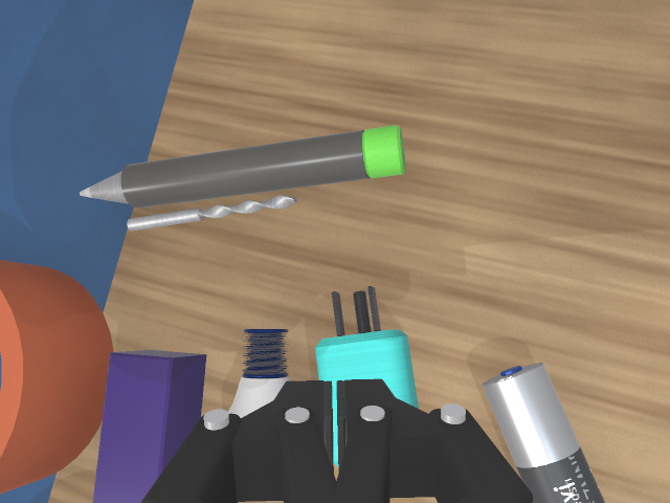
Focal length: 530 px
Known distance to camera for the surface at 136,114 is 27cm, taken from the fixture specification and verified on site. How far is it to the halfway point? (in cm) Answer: 13.5cm
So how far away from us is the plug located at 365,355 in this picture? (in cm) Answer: 19.2cm
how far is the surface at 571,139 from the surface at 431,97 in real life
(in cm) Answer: 6.1cm
